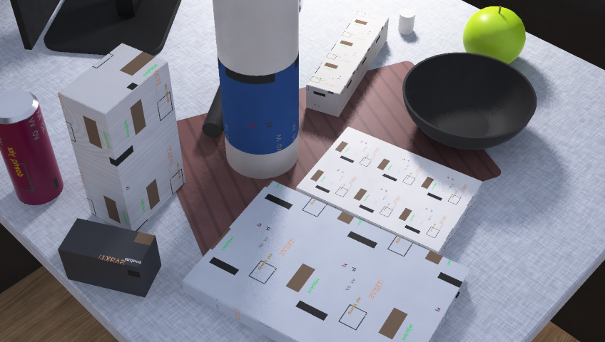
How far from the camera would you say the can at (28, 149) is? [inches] roughly 33.1 inches
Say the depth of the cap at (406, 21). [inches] roughly 44.2 inches
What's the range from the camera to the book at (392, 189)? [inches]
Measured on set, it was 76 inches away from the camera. 76 inches
